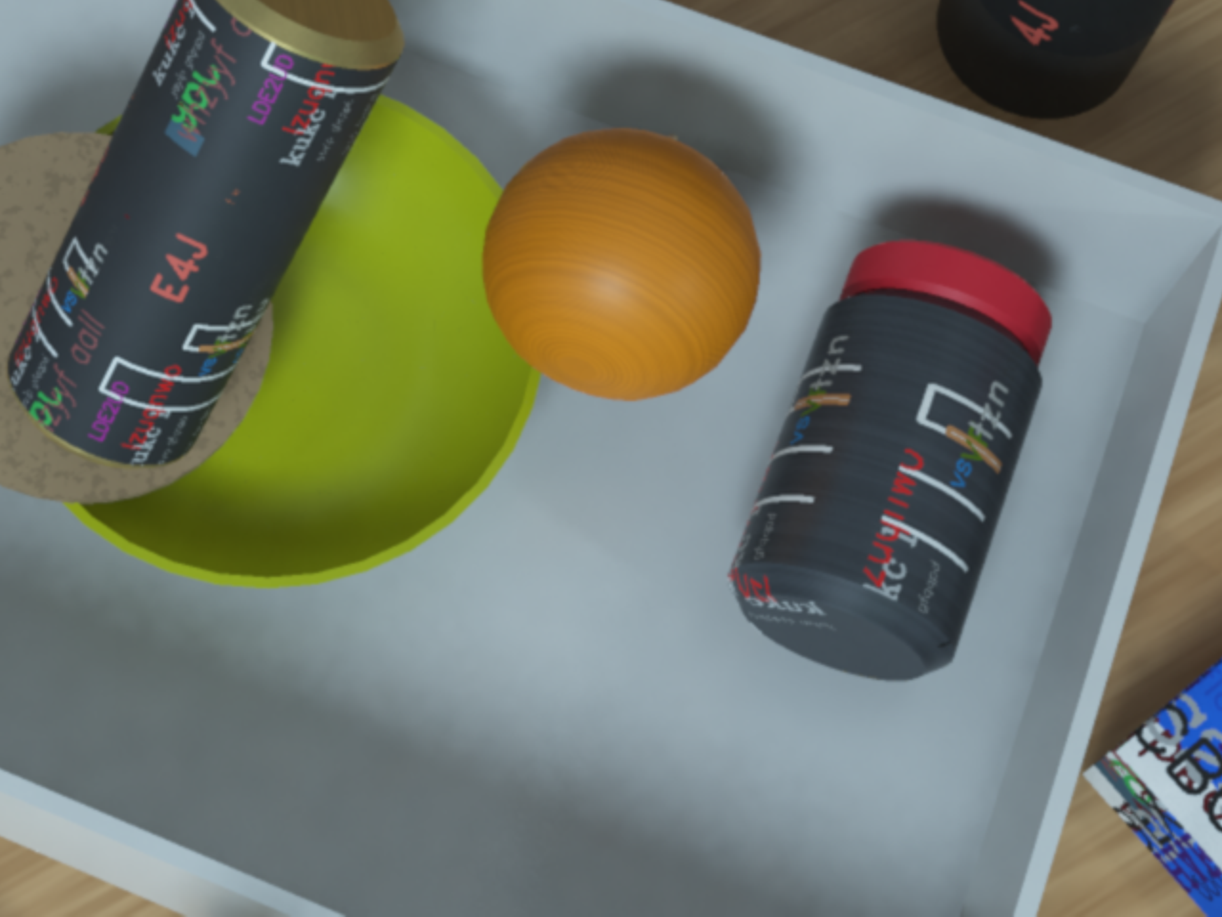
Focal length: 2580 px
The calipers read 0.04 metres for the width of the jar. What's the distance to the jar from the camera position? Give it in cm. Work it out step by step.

True size = 4.0 cm (from the question)
Opposite edges: (785, 421), (1004, 494)
Size in pixels = √((1004 - 785)² + (494 - 421)²) = 231 px
Depth = focal length × true size / size in pixels = 2580 × 4.0 / 231 = 44.7 cm
